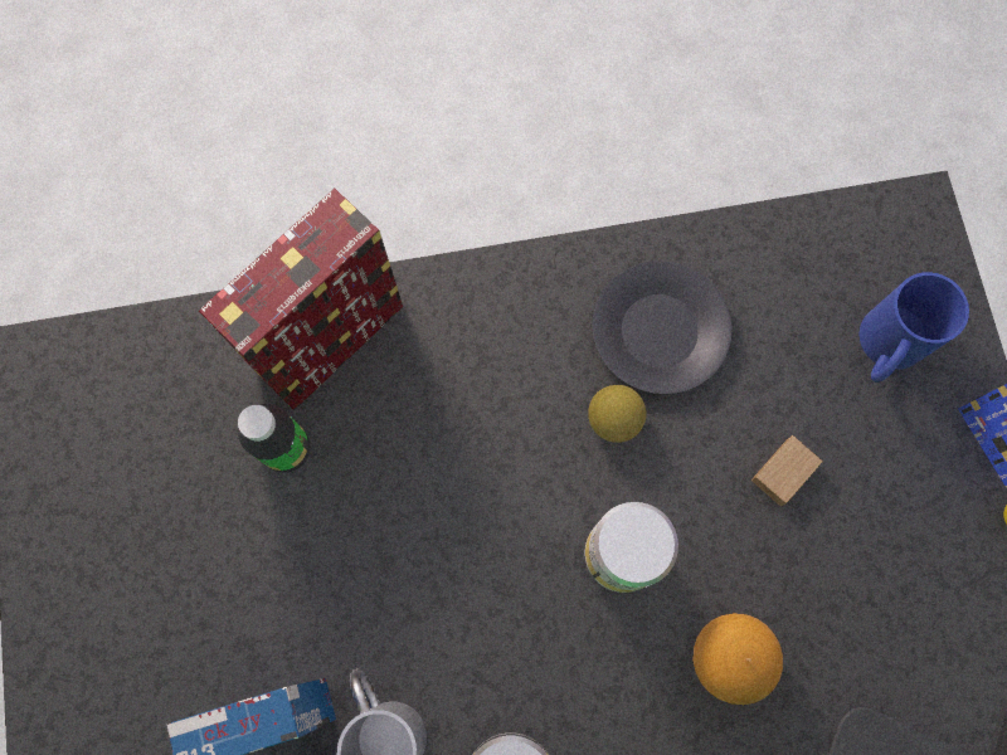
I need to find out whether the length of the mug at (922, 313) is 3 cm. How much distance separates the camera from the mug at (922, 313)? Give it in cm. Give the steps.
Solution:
Physical size ≈ 10.9 cm
Edge pixels: (865, 351), (959, 289)
Size in pixels = sqrt((959 - 865)^2 + (351 - 289)^2) = 113 px
Focal length ≈ 1000 px
Distance from the camera = focal length * physical size / size in pixels = 1000 * 10.9 / 113 = 96.5 cm
